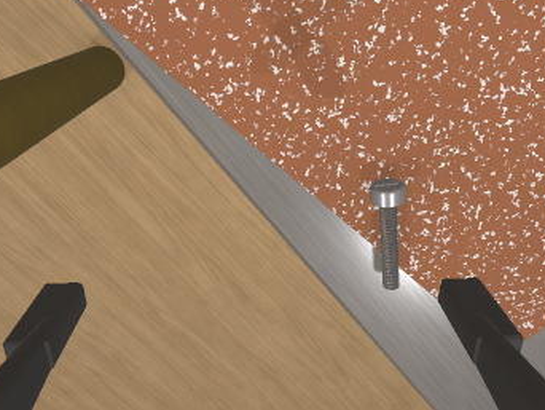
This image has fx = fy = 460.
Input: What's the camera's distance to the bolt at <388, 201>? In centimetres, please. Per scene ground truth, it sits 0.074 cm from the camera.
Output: About 15 cm, going by the photo. Is 0.074 cm a typo?
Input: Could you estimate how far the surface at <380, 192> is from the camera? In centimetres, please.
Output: About 15 cm.
